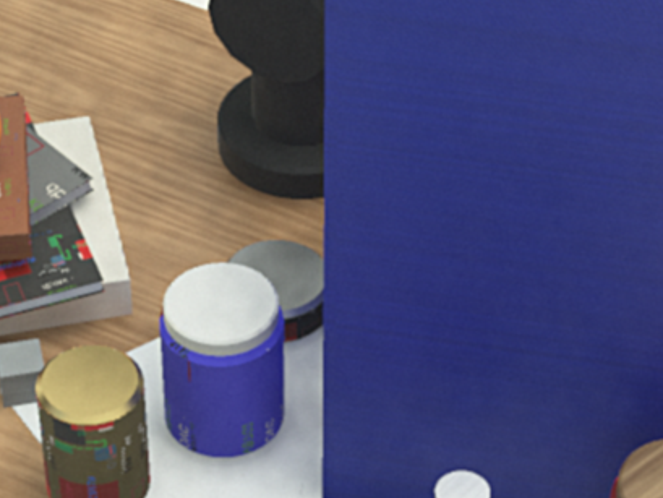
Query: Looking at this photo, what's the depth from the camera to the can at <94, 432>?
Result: 1.67 meters.
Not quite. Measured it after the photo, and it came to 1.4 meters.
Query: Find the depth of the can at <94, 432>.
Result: 1.4 meters.
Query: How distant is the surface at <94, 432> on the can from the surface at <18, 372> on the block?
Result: 0.13 meters.
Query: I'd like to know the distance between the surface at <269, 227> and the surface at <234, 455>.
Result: 0.21 meters.
